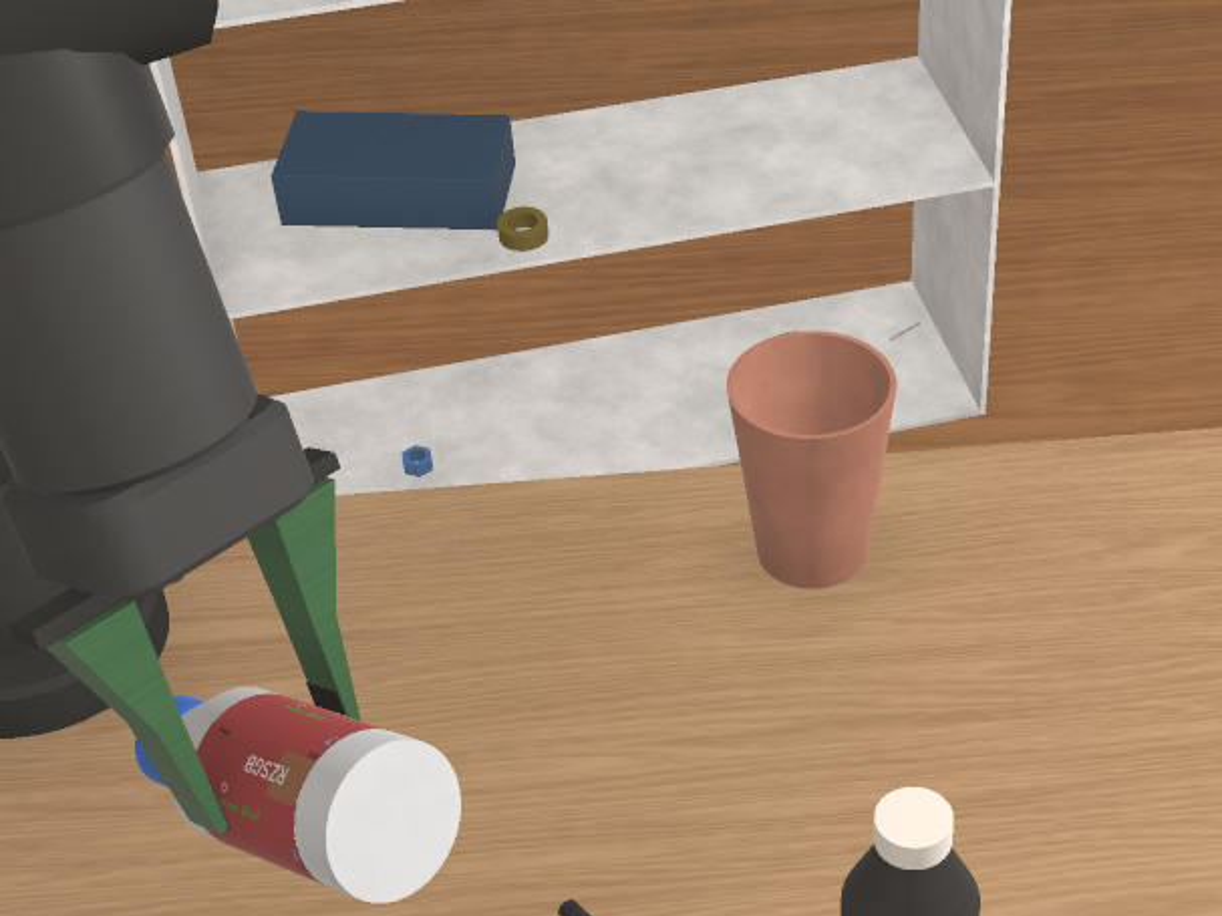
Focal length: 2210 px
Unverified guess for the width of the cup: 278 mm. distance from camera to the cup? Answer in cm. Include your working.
Physical size ≈ 7.0 cm
Edges: (741, 460), (882, 460)
Size in pixels = 882 - 741 = 141 px
Depth = focal length × physical size / size in pixels = 2210 × 7.0 / 141 = 109.7 cm
